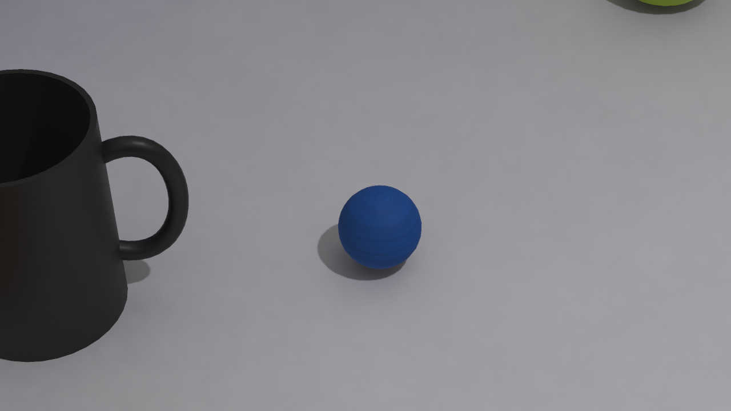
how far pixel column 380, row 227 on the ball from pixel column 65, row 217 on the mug 0.156 meters.
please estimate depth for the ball 0.695 meters.
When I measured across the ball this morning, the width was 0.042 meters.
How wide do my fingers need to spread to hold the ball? 0.042 meters.
